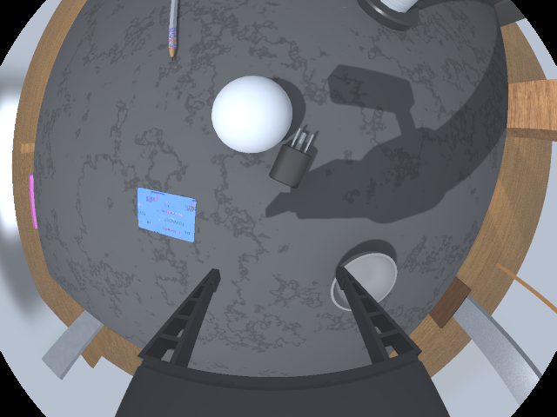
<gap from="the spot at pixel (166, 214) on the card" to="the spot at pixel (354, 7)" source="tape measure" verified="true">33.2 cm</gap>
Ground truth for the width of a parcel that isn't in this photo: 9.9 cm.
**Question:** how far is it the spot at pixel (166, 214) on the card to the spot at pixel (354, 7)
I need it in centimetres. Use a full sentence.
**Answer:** A string stretched from the spot at pixel (166, 214) on the card to the spot at pixel (354, 7) would measure 33.2 centimetres.

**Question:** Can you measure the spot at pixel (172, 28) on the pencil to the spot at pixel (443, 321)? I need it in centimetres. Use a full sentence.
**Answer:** In the real scene, the spot at pixel (172, 28) on the pencil and the spot at pixel (443, 321) are separated by 197.4 centimetres, point to point.

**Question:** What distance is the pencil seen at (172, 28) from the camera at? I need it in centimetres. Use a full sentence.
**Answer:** The distance from the camera to the pencil seen at (172, 28) is 12.7 centimetres.

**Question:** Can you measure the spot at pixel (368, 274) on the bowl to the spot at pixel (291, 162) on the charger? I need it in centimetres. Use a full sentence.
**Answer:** The direct distance between the spot at pixel (368, 274) on the bowl and the spot at pixel (291, 162) on the charger works out to 16.6 centimetres.

